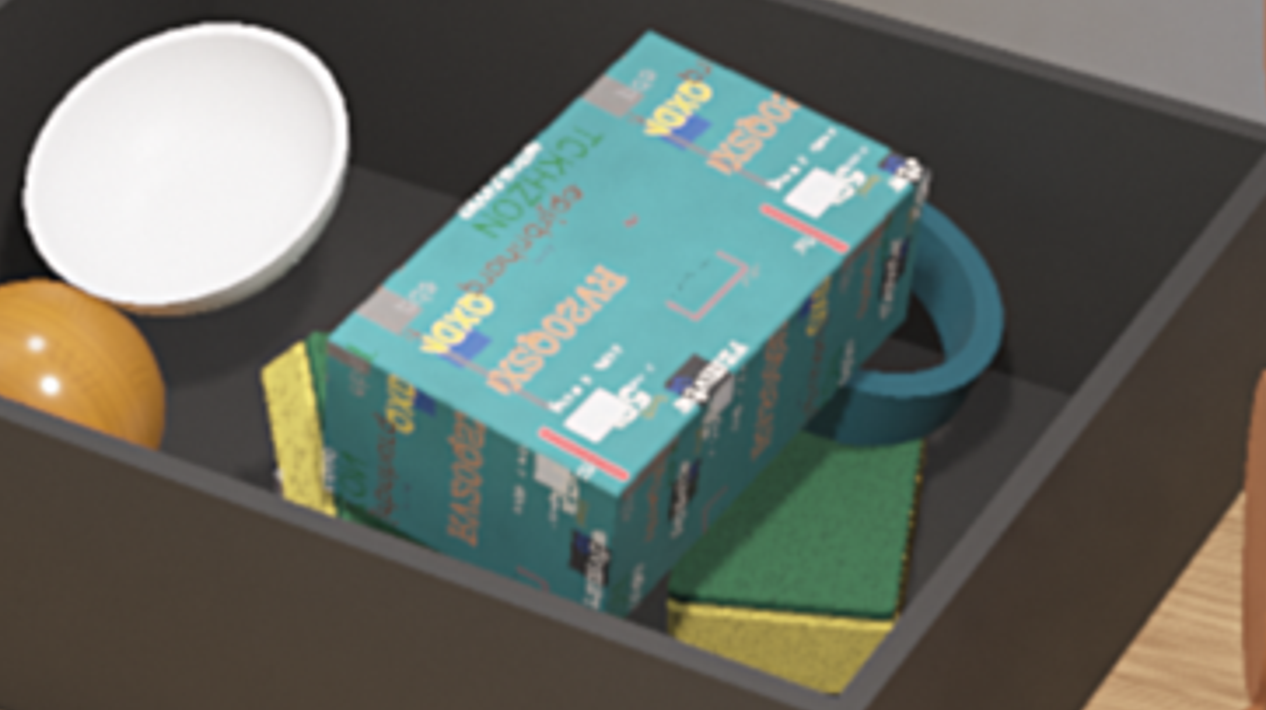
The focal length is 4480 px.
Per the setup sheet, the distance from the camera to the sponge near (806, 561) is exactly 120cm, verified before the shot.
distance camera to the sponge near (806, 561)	120cm
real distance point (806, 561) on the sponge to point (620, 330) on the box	11cm
